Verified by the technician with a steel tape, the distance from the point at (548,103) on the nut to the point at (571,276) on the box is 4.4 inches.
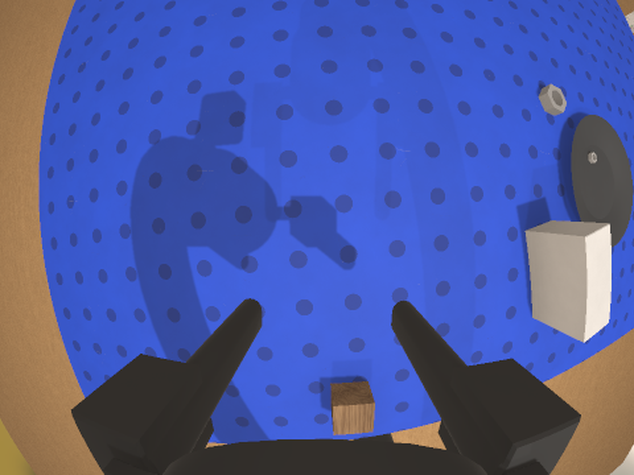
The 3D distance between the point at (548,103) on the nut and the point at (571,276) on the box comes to 4.4 inches.
